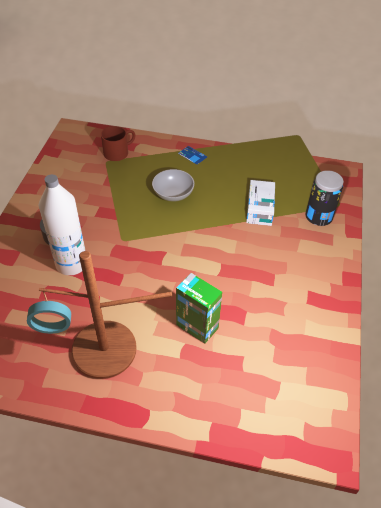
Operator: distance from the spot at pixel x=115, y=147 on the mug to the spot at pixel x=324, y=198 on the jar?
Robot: Estimated: 26.8 inches.
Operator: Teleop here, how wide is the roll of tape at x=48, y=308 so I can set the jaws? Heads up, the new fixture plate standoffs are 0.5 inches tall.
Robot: Maybe 3.6 inches.
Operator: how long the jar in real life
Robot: Approximately 6.5 inches.
